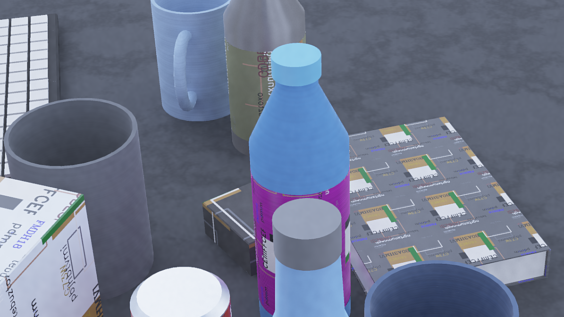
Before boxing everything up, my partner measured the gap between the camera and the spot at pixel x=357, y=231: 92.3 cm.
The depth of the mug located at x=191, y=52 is 108.3 cm.
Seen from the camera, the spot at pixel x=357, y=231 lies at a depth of 92.3 cm.
